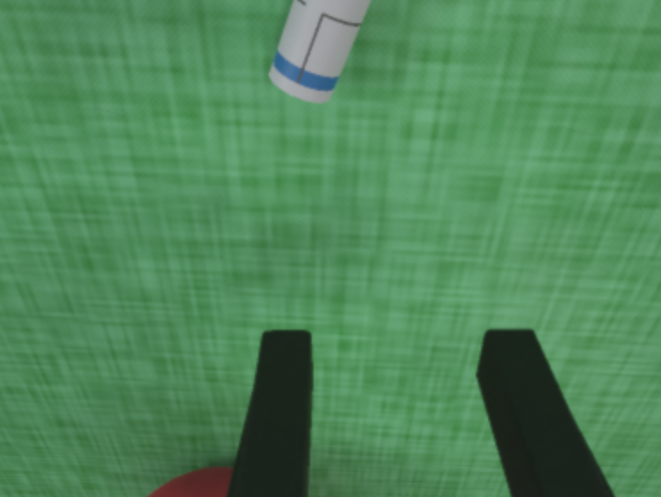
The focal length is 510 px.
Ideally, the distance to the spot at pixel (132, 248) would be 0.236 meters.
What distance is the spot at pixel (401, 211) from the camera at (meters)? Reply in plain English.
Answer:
Somewhere near 0.204 meters.
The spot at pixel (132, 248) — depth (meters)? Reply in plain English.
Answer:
Close to 0.22 meters.
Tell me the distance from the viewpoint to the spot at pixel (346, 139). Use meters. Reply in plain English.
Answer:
It's roughly 0.187 meters from the lens.
